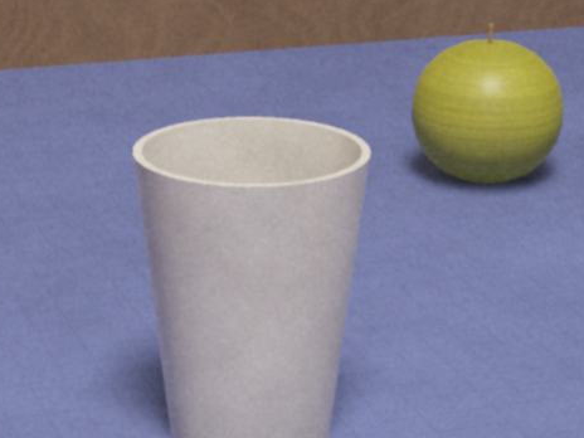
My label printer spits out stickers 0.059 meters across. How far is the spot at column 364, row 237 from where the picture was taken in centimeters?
~103 centimeters
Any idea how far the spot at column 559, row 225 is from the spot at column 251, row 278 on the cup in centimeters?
~33.4 centimeters
